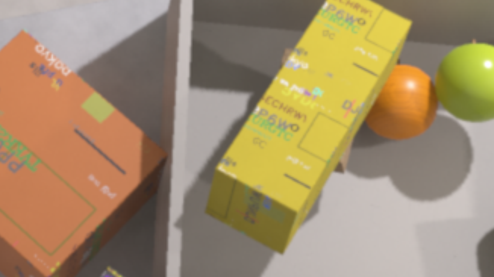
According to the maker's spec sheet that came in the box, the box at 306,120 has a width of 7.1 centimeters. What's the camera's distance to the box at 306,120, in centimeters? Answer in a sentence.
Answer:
The camera is separated from the box at 306,120 by 111.4 centimeters.
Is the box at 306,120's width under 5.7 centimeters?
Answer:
Nope.
